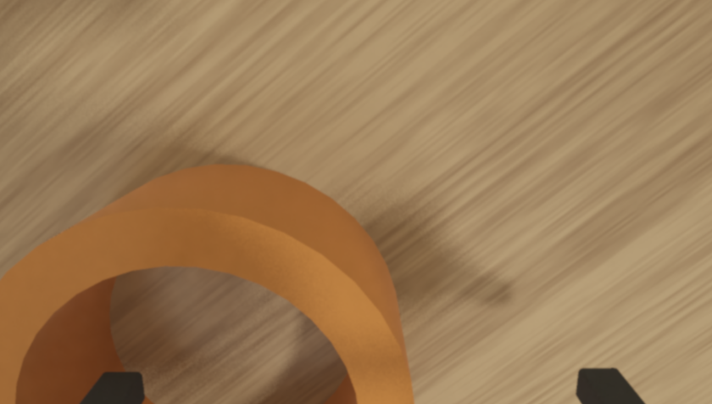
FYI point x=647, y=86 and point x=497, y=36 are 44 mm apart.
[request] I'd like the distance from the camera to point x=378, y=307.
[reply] 117 mm
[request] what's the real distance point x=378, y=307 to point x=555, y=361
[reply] 84 mm
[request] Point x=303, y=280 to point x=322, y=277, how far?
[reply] 4 mm
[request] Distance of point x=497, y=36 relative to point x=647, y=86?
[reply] 44 mm
